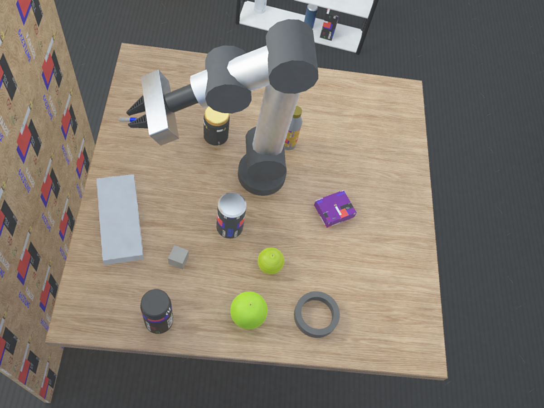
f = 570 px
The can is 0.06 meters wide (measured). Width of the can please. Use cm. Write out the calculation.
True size ≈ 6.0 cm (given)
Answer: 6.0 cm
